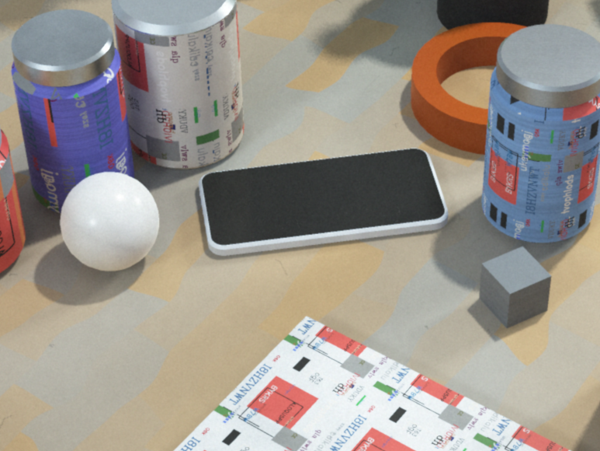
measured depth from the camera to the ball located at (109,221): 896 millimetres
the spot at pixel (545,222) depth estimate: 925 millimetres
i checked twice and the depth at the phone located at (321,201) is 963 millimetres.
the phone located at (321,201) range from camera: 963 millimetres
